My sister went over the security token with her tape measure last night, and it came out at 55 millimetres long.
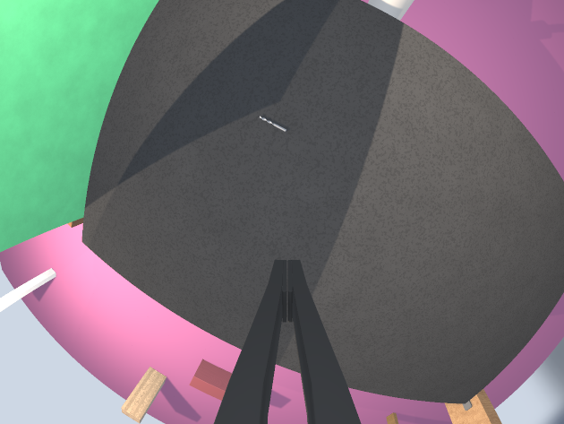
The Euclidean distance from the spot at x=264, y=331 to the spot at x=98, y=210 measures 638 millimetres.
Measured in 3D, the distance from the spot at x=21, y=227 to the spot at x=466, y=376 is 1437 millimetres.
